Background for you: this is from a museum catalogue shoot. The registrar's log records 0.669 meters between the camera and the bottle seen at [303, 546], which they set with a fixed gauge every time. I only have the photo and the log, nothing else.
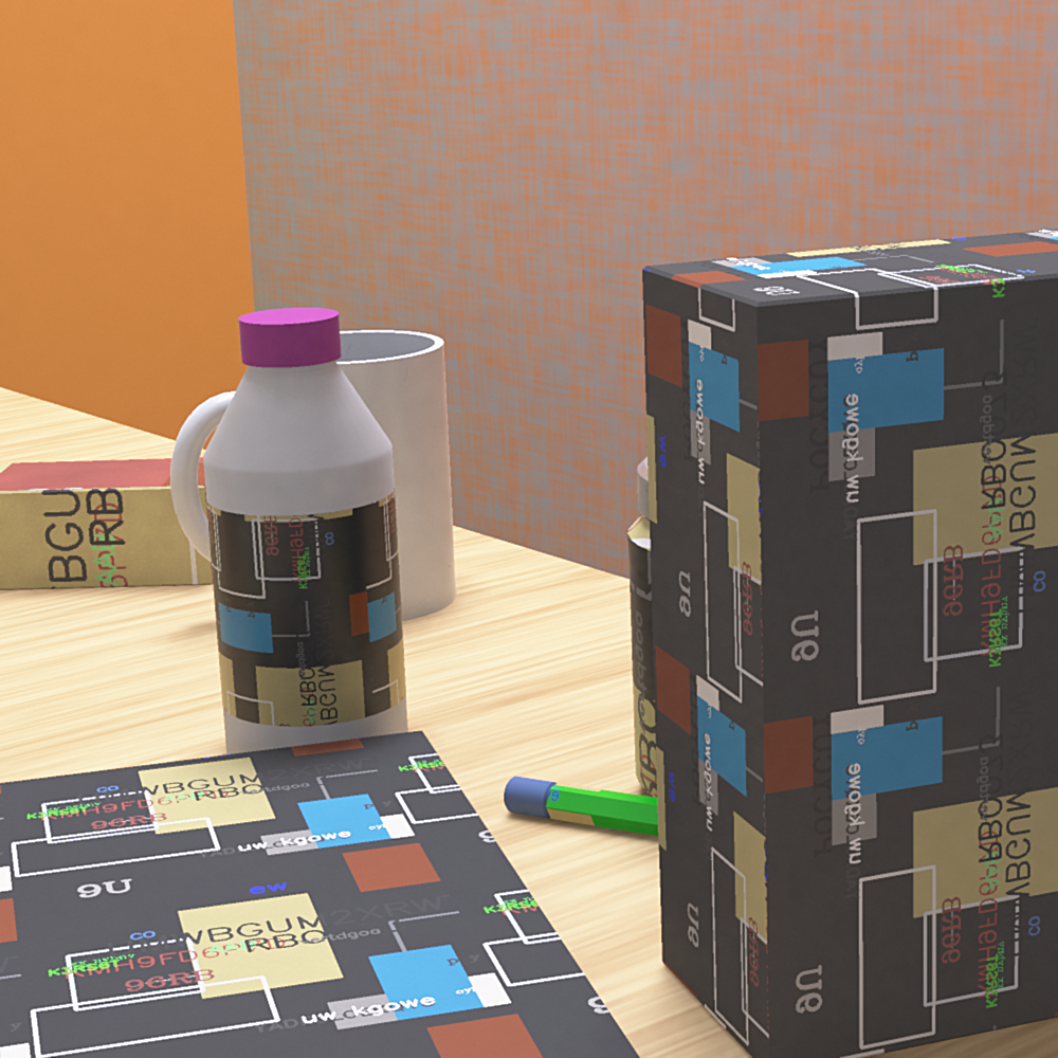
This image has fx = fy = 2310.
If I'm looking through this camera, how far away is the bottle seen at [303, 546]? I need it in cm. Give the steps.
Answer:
Distance: about 66.9 cm, as given
So the depth is 66.9 cm.
